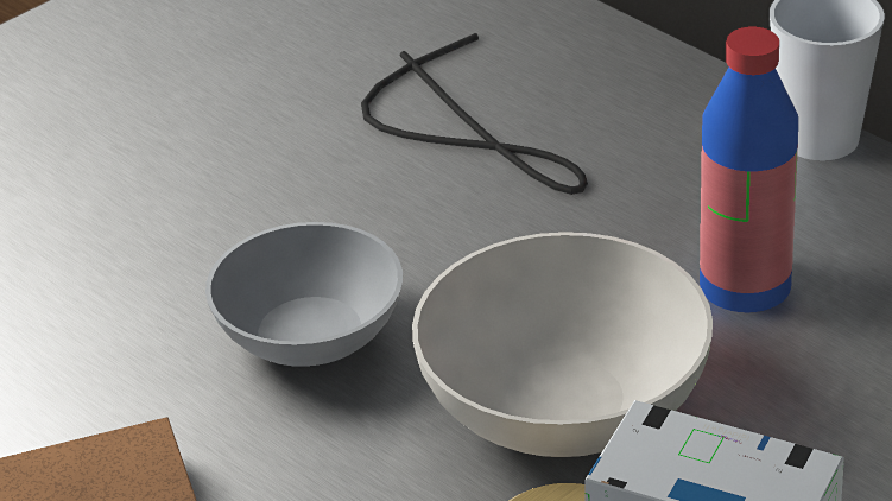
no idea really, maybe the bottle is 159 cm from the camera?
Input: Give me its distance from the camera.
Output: 138 cm
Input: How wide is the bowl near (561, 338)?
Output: 17 cm
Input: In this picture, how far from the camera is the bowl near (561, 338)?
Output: 141 cm
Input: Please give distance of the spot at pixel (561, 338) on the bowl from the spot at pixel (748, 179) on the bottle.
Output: 15 cm
